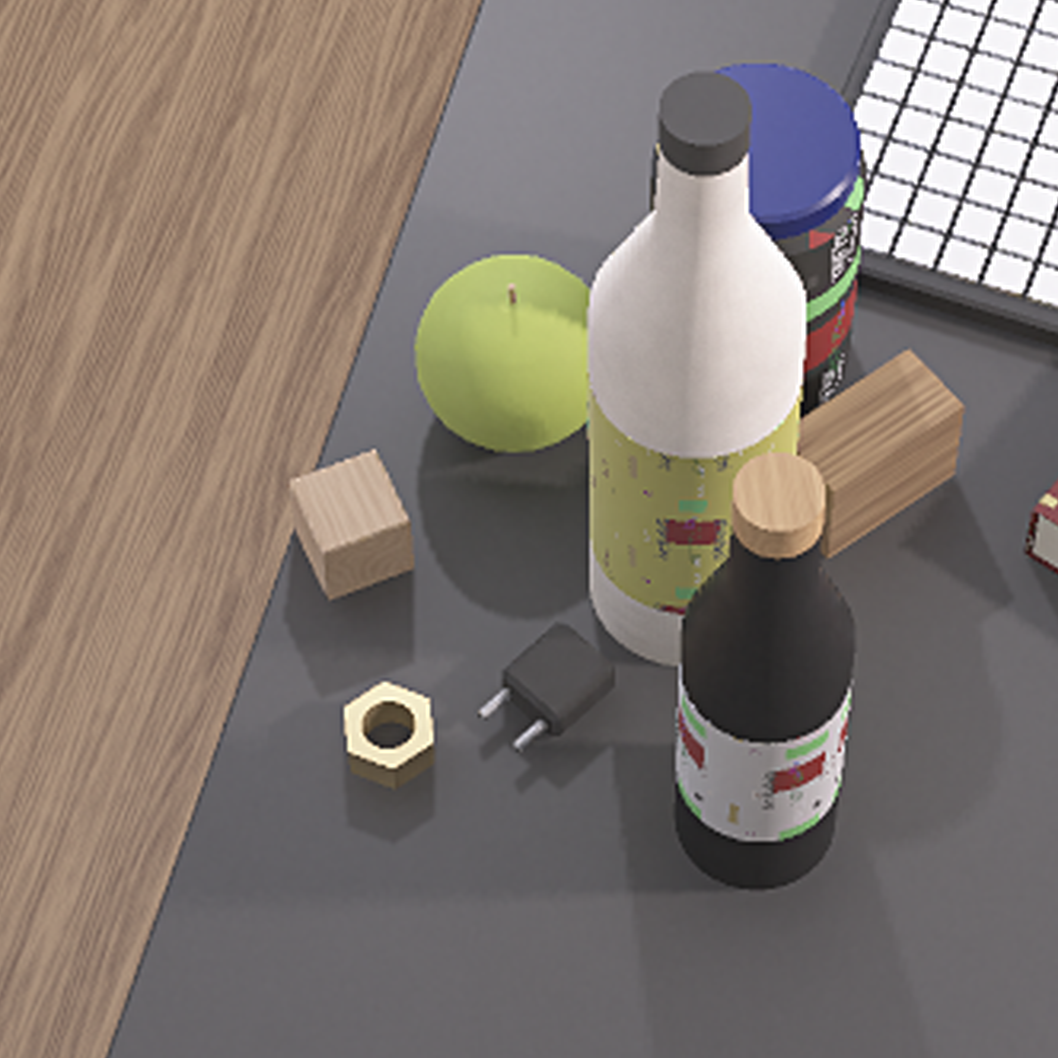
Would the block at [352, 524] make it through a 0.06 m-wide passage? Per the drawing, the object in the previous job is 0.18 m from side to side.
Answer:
Yes.
